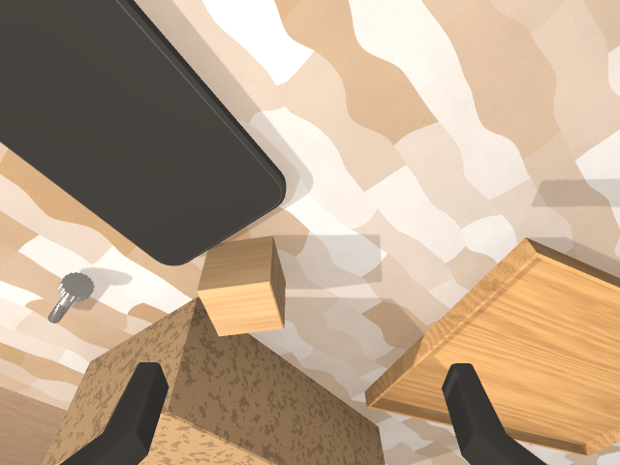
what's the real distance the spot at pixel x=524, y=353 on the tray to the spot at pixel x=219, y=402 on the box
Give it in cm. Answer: 18.5
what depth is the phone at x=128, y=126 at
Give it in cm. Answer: 13.7
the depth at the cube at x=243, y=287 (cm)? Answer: 15.8
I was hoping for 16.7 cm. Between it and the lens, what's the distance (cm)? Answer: 15.8
